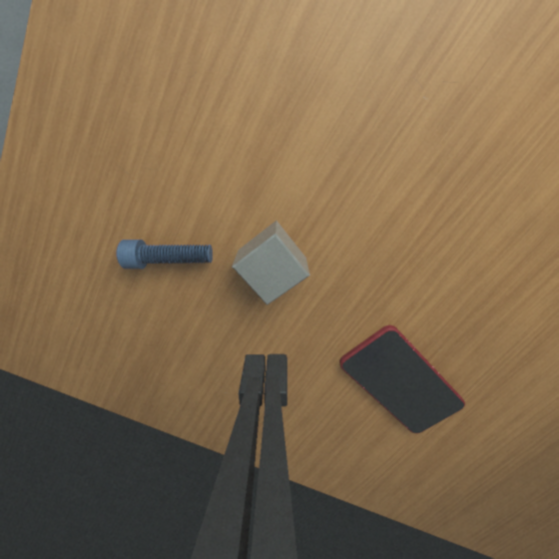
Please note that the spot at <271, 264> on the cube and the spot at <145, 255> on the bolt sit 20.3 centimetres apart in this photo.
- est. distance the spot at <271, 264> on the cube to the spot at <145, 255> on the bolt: 20.3 centimetres
